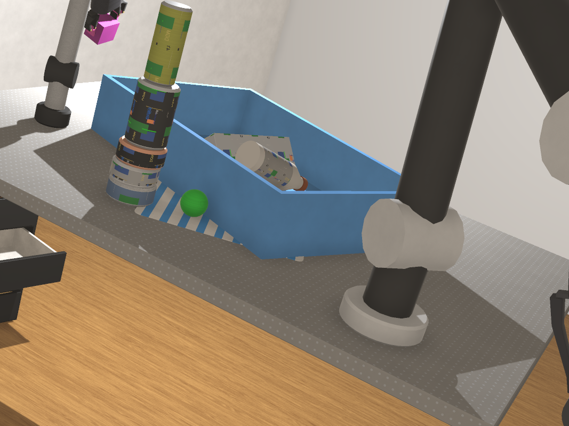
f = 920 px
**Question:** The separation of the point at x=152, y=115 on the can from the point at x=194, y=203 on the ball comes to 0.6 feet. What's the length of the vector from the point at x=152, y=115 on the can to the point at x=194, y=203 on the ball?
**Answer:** 0.6 feet

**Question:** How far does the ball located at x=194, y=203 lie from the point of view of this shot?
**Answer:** Around 5.6 feet

